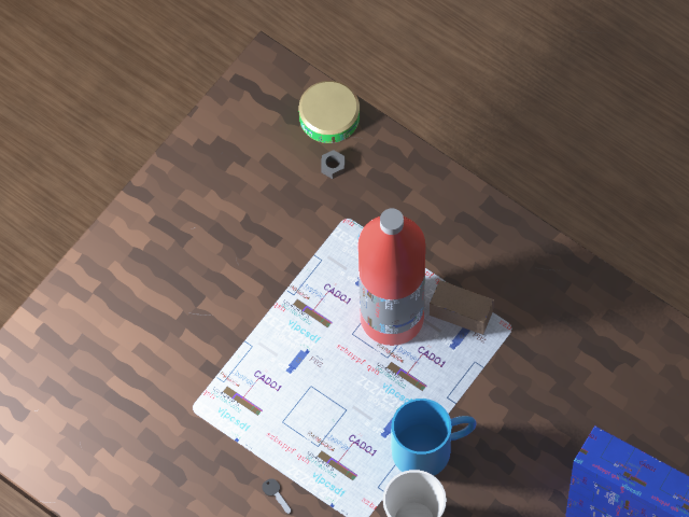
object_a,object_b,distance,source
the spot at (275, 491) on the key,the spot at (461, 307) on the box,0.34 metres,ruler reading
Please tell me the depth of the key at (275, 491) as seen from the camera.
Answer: The camera is 3.93 metres from the key at (275, 491).
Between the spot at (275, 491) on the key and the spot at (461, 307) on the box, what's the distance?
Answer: I get 0.34 metres.
